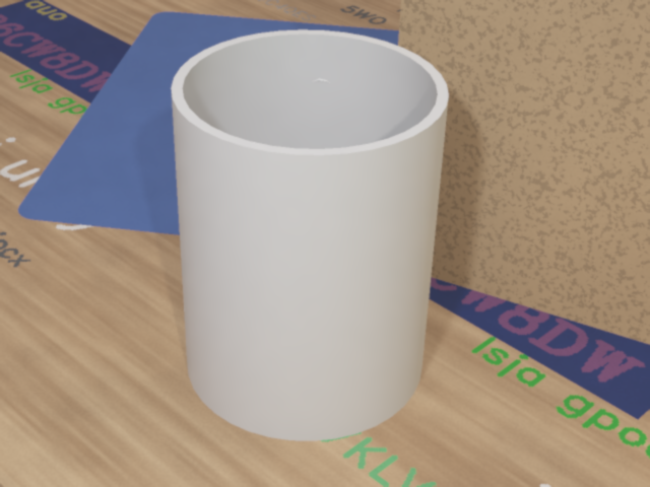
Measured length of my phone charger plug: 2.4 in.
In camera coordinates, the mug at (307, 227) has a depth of 11.4 in.
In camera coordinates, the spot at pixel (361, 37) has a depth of 13.3 in.
